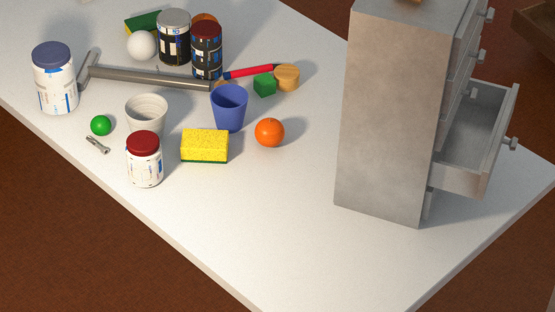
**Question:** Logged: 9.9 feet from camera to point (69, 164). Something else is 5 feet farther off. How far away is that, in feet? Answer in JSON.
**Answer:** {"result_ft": 14.9}

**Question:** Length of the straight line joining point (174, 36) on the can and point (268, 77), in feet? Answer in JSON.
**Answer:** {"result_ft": 0.7}

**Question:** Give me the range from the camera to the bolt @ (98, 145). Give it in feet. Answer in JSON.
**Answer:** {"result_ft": 6.7}

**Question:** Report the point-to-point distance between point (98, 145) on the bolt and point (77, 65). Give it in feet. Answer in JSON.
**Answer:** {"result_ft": 0.9}

